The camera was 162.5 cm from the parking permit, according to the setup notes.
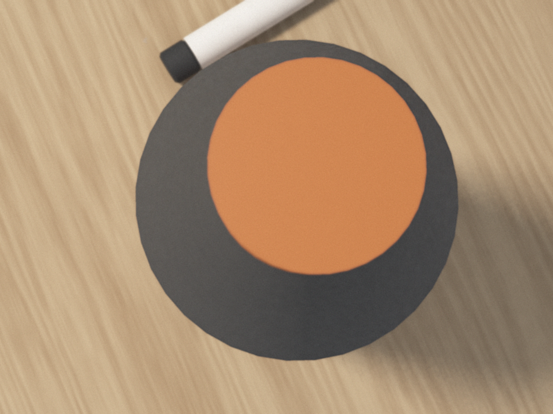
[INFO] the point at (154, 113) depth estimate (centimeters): 28.8
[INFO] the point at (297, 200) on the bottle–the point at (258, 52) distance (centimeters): 5.6
